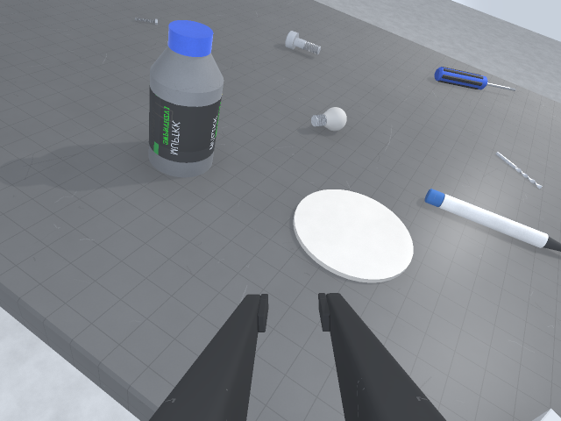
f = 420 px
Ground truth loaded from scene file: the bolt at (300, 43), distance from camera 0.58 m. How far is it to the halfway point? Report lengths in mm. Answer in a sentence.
Going by the figure you gave, it's 290 mm.
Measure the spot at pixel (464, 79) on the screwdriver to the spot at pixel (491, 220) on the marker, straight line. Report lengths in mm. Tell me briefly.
Straight line: 326 mm.
